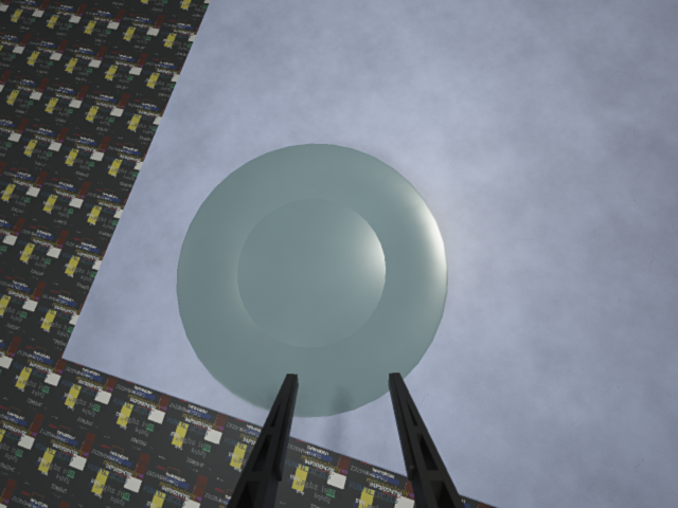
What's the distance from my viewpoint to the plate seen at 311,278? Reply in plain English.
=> Approximately 250 millimetres.
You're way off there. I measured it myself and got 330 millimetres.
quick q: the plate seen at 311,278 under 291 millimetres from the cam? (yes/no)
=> No
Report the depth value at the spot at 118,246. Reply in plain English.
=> The camera is 364 millimetres from the spot at 118,246.
